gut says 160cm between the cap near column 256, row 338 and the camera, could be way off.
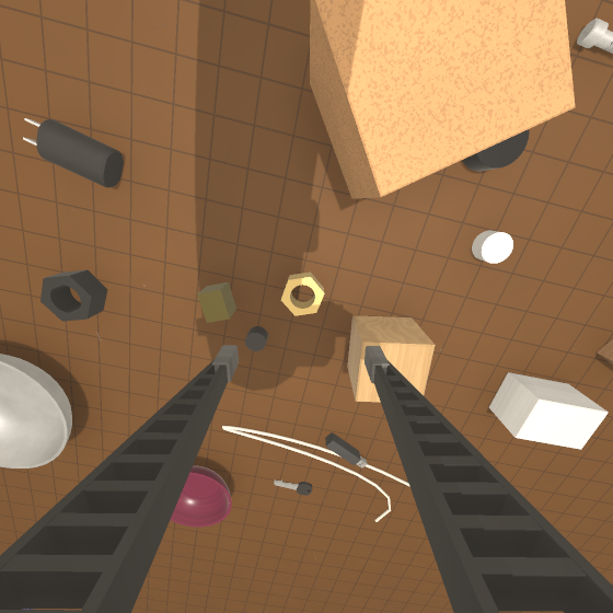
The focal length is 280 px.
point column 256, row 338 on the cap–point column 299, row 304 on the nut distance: 5cm
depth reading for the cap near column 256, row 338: 25.1cm
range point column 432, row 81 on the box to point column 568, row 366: 29.9cm
